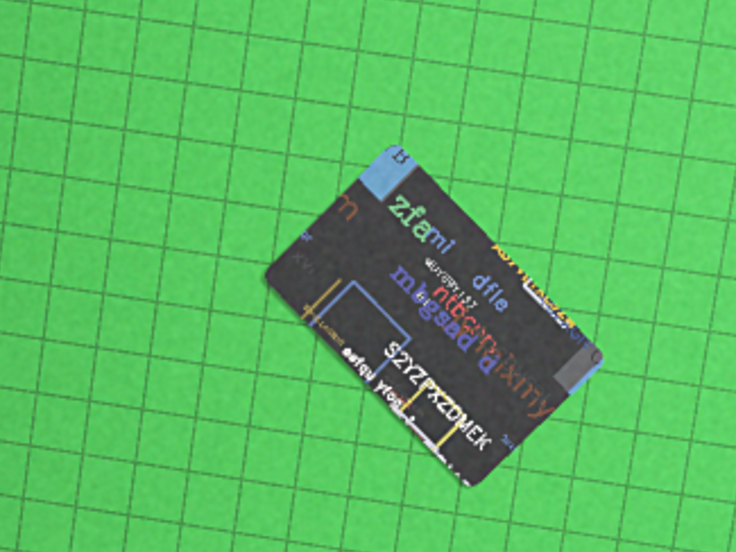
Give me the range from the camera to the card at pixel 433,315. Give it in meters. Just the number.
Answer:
0.3
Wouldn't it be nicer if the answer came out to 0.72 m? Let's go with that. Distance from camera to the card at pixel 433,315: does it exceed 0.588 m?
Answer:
No
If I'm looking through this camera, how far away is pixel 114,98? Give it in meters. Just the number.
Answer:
0.315
